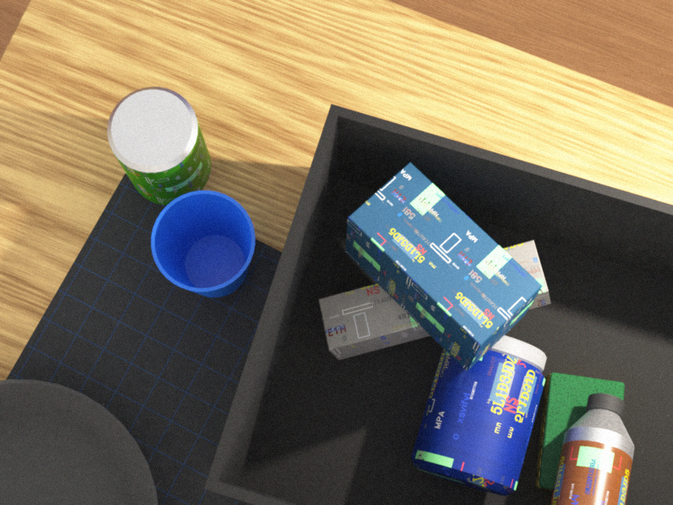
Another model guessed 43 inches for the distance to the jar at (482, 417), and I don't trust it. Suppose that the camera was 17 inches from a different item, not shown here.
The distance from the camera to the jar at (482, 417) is 34 inches.
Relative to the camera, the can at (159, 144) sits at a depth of 36 inches.
